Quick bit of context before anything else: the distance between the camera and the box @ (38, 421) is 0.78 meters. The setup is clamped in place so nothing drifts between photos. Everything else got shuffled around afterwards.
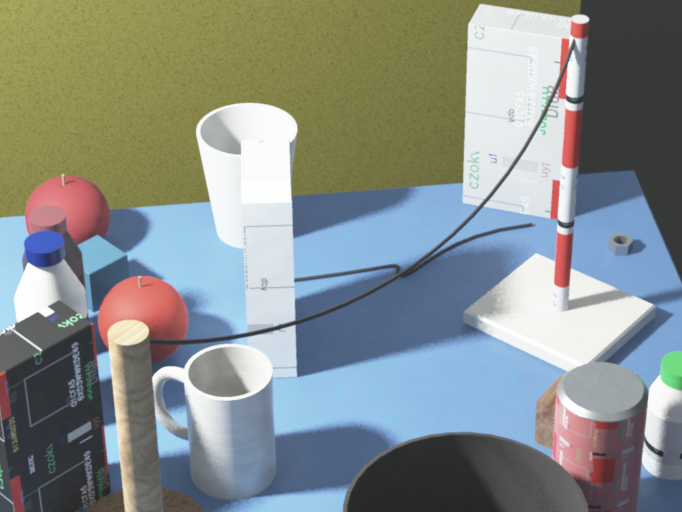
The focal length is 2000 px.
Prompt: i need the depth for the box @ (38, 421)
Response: 0.78 meters

